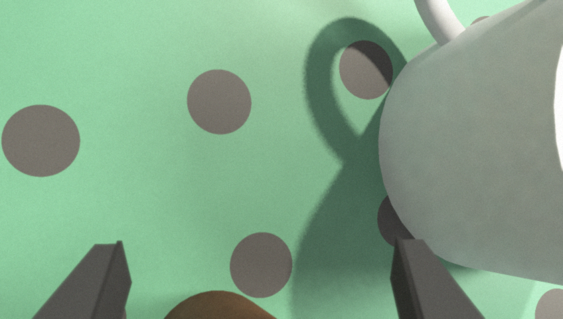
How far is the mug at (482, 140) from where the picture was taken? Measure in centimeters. approximately 14.6 cm
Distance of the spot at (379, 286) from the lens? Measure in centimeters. approximately 19.7 cm
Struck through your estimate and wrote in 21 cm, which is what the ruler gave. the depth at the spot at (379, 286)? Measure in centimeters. 21 cm
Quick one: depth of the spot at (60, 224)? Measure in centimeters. approximately 17.6 cm
